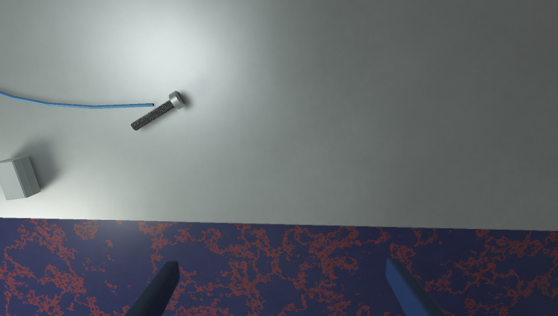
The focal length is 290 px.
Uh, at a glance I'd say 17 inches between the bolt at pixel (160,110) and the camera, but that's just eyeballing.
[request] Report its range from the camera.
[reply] around 12.8 inches
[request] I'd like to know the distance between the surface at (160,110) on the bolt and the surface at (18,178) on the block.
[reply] around 7.5 inches
